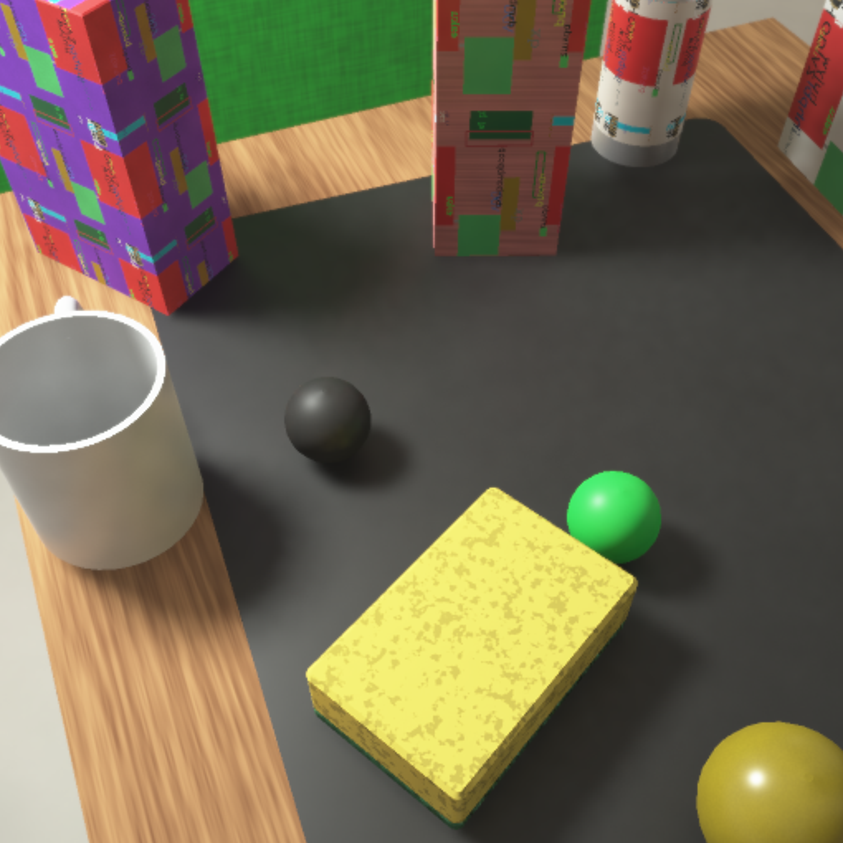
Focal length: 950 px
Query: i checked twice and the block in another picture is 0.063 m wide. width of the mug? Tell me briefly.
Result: It's about 0.074 m across.
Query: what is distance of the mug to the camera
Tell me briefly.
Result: Somewhere near 0.427 m.
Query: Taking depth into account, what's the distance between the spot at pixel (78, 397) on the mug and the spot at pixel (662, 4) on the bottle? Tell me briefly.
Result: Roughly 0.369 m.
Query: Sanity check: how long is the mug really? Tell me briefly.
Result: It's about 0.108 m long.
